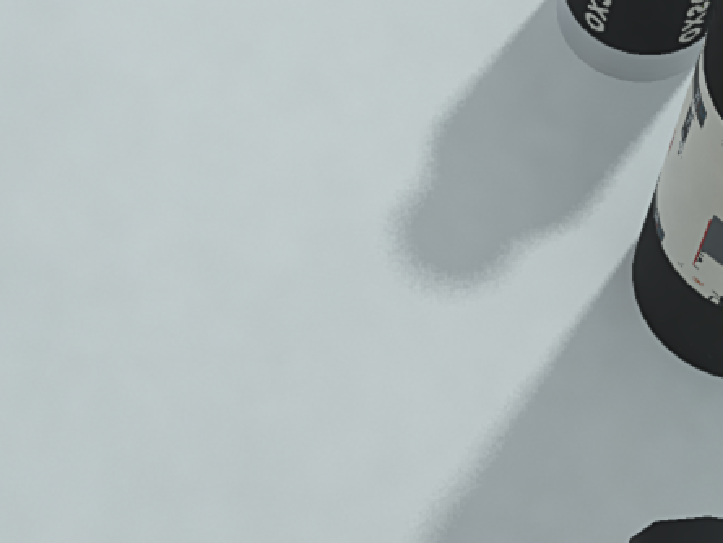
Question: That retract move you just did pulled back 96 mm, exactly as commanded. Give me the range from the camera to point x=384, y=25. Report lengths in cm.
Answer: About 75.4 centimetres.

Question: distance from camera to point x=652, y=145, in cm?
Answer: About 74.2 centimetres.

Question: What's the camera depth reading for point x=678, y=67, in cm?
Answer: About 74.7 centimetres.

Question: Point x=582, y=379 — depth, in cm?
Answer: About 71.1 centimetres.

